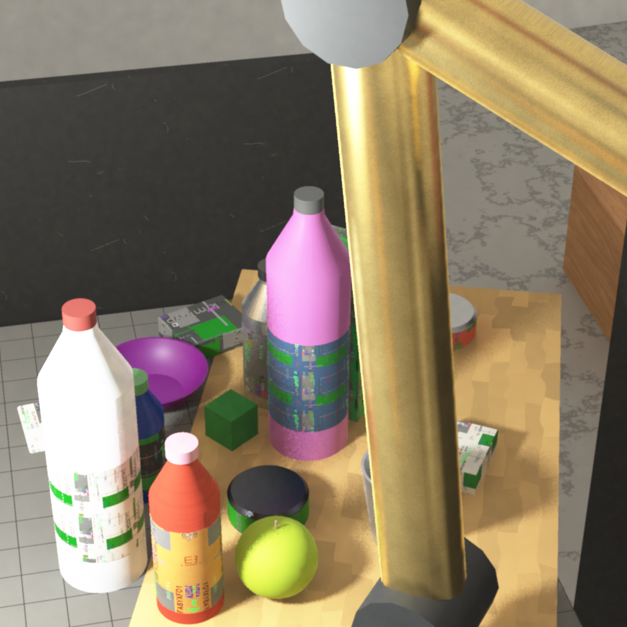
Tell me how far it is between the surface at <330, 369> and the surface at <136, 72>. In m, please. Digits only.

0.56

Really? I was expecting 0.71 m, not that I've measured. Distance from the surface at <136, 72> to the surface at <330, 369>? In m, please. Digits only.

0.56

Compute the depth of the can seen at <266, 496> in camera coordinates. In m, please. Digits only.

1.62

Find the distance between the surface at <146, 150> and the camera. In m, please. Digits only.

2.06

